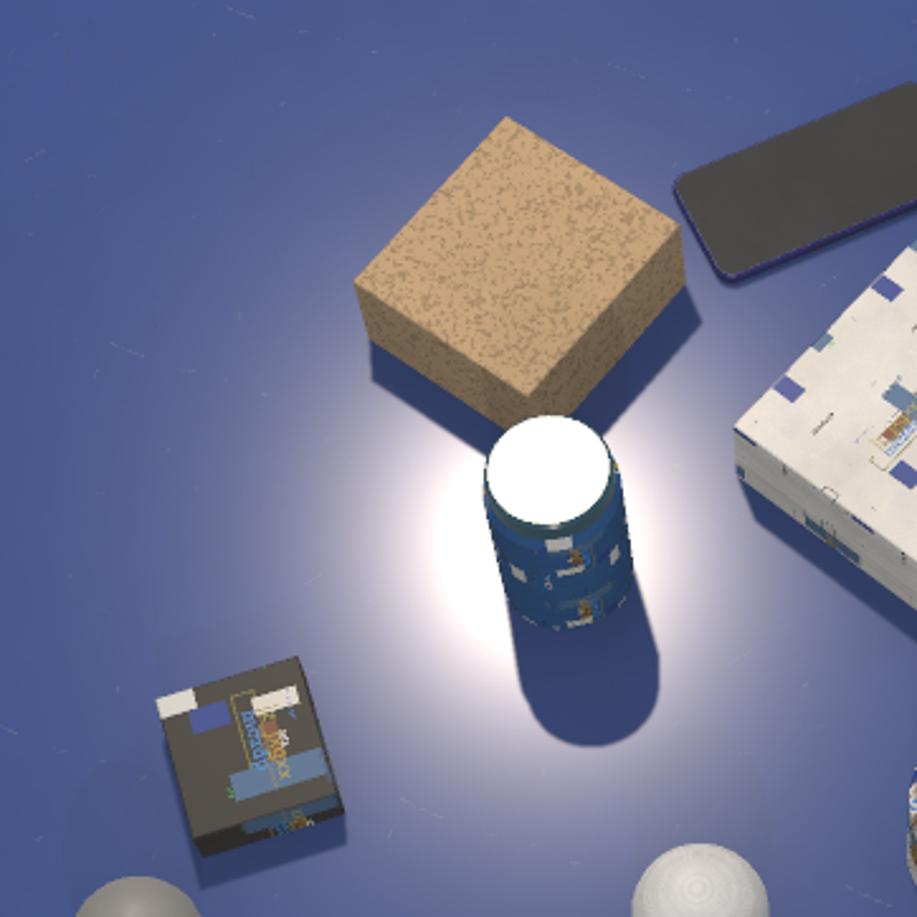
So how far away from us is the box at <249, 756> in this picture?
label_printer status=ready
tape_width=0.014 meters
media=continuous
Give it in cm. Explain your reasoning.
Real size: about 7.5 cm
Edge pixels: (179, 778), (322, 734)
Apparent size = sqrt((322 - 179)^2 + (778 - 734)^2) = 150 px
Focal length: about 3050 px
Distance = focal length * real size / apparent size = 3050 * 7.5 / 150 = 152.5 cm
